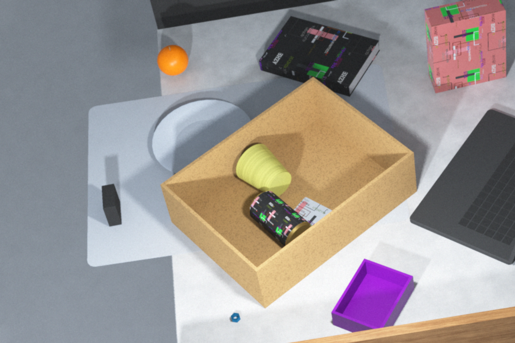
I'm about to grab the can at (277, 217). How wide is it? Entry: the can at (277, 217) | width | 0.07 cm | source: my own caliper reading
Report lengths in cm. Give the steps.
0.07 cm can't be right, so I'll go by the picture.
Depth ≈ 270.0 cm
Edge pixels: (267, 230), (288, 205)
Size in pixels = sqrt((288 - 267)^2 + (230 - 205)^2) = 33 px
Focal length ≈ 1380 px
True size = depth * size in pixels / focal length = 270.0 * 33 / 1380 = 6.5 cm
